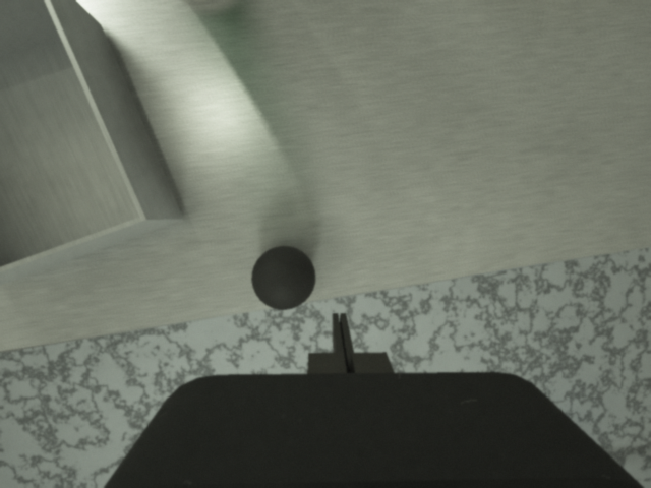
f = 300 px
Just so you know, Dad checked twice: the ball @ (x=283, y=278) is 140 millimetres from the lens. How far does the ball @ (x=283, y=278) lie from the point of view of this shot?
140 millimetres
